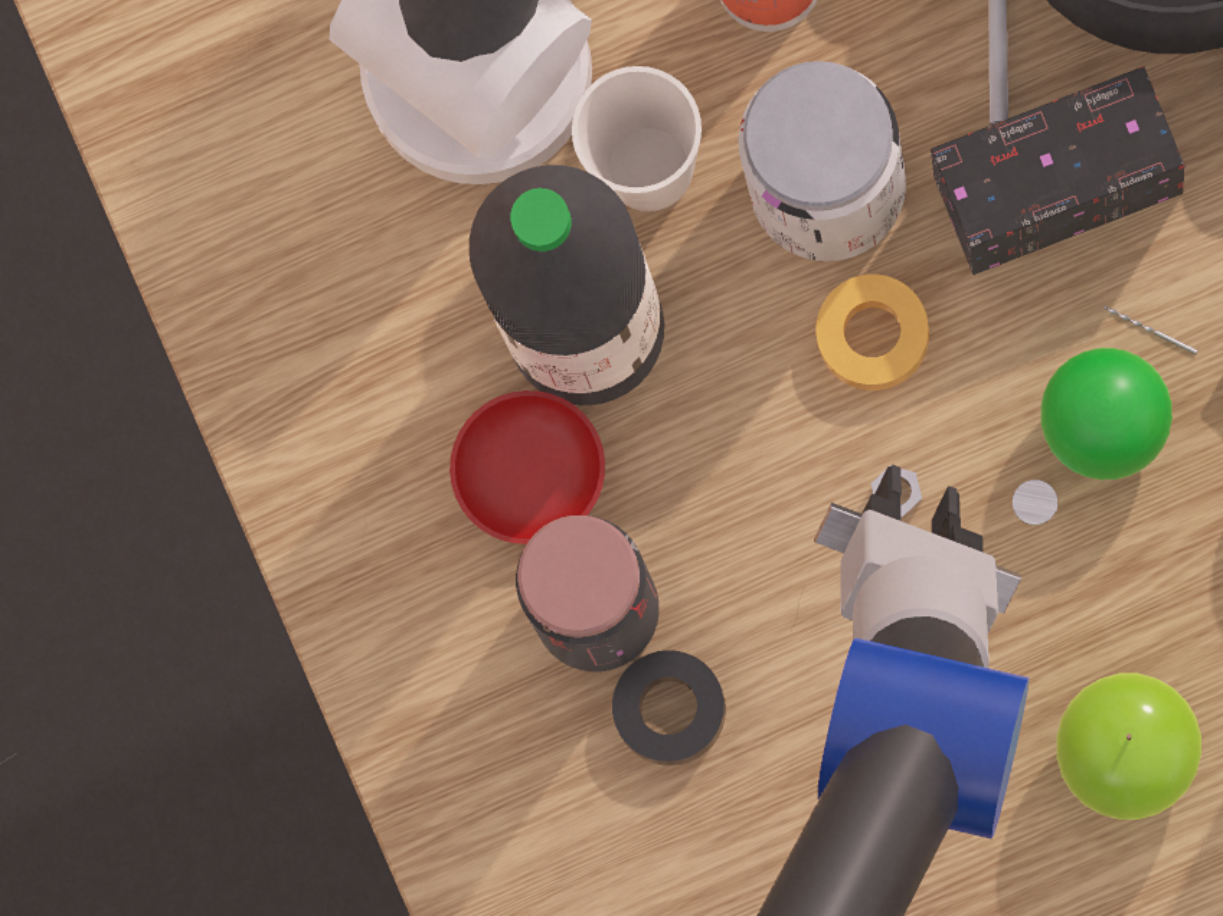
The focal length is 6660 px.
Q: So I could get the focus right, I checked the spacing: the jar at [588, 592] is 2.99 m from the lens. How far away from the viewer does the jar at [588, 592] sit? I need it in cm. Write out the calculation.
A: Distance = 299.0 cm (given)
No estimate is needed, so the answer is 299.0 cm.
